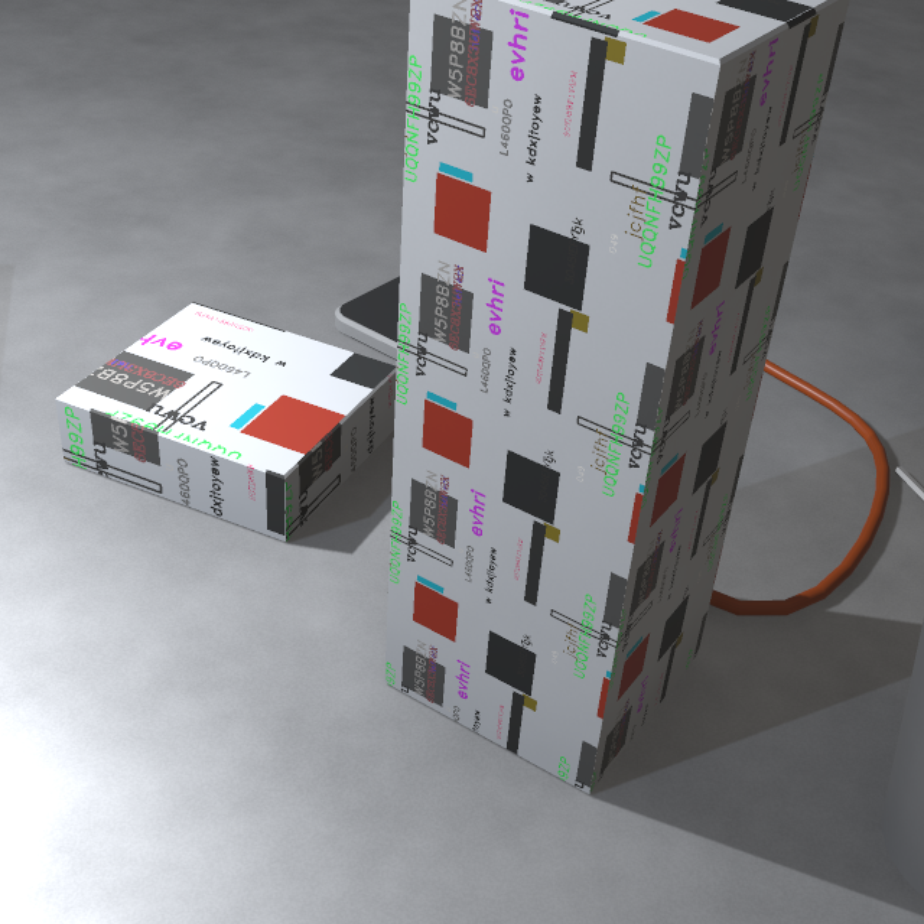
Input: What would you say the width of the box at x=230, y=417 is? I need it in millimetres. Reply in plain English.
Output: Edge to edge, the box at x=230, y=417 spans 97mm.
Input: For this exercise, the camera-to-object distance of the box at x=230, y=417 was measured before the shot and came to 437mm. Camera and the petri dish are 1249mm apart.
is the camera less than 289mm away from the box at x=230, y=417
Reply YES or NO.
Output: NO
